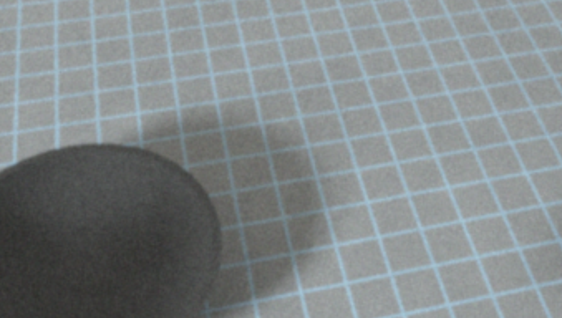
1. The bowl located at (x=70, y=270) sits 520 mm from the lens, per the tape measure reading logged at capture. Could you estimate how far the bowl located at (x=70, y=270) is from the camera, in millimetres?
520 mm
